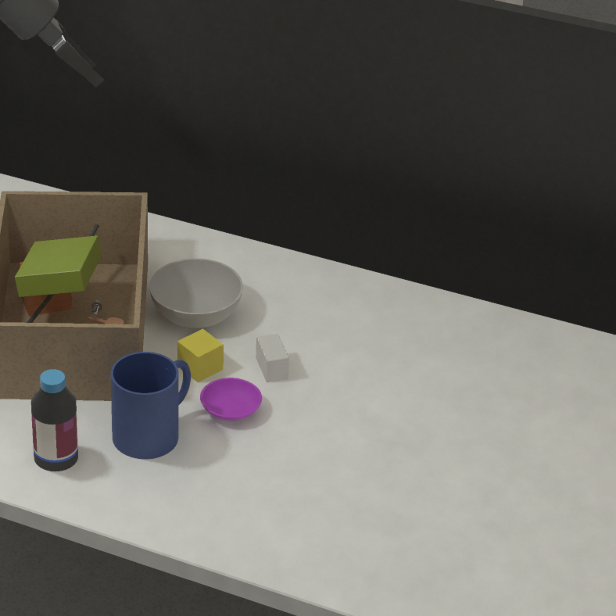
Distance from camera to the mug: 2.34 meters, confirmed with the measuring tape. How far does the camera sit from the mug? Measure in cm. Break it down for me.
Depth = 234.0 cm (your figure)
There's nothing to calculate: the depth is 234.0 cm.
